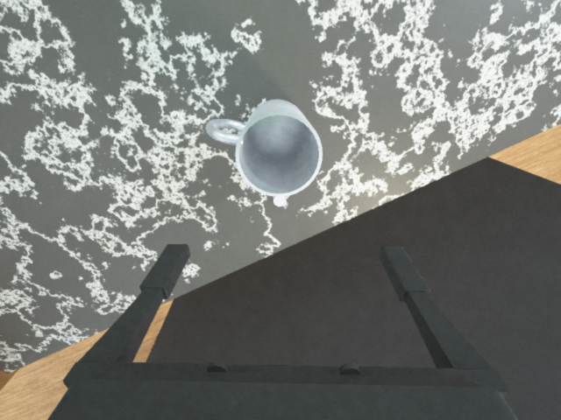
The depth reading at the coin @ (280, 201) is 37 centimetres.
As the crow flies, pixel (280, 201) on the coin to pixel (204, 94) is 17 centimetres.
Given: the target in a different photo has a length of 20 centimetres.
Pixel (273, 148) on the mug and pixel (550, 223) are 67 centimetres apart.
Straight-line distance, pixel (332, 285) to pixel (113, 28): 71 centimetres.
